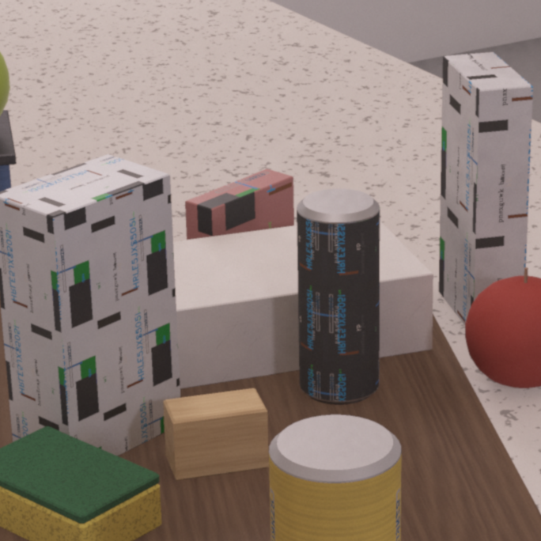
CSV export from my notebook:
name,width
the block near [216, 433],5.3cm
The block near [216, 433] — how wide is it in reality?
5.3cm
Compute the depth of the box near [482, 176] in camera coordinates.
111.5cm
